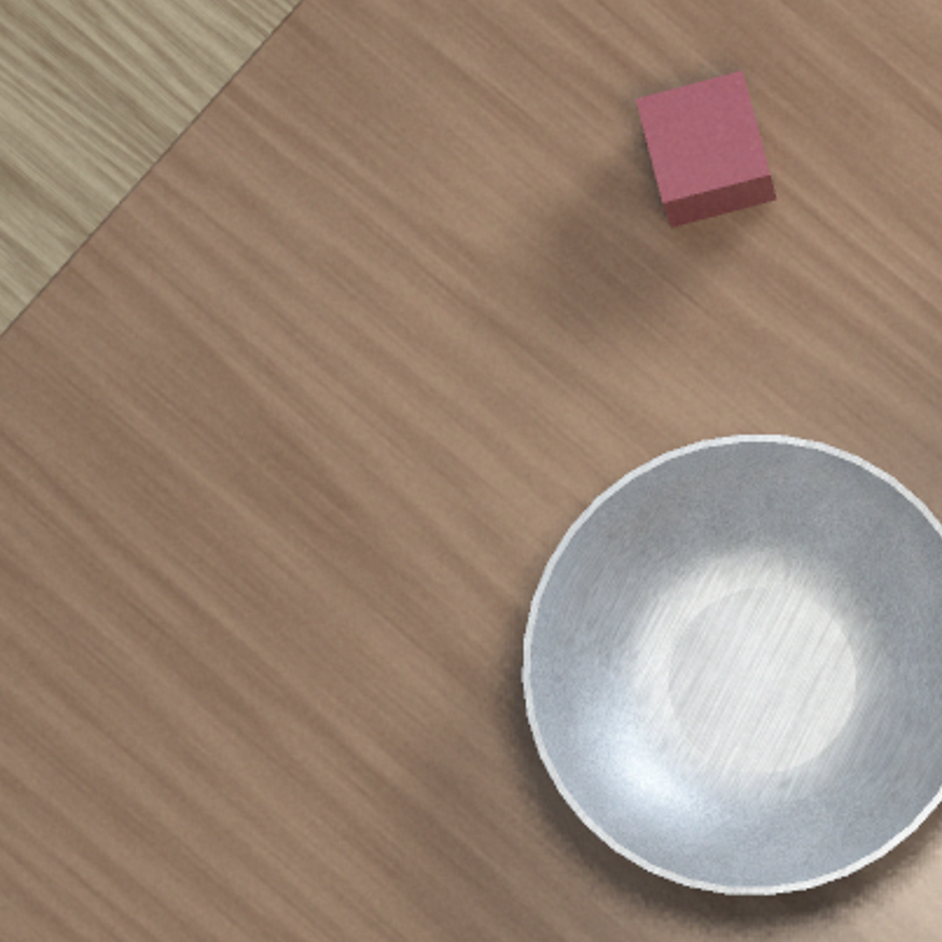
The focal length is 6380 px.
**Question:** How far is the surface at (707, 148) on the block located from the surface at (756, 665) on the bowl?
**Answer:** 0.22m

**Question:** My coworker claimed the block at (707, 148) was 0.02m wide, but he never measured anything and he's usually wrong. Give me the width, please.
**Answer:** 0.05m

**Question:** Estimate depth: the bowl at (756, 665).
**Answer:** 2.67m

